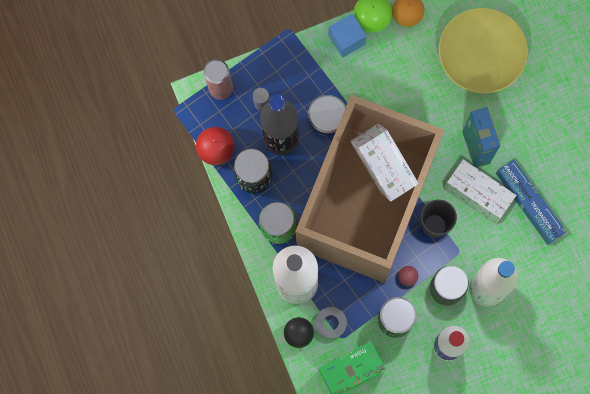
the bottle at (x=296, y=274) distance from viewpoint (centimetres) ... 252
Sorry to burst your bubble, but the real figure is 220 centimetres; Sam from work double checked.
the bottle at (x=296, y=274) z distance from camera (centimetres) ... 220
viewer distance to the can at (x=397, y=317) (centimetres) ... 233
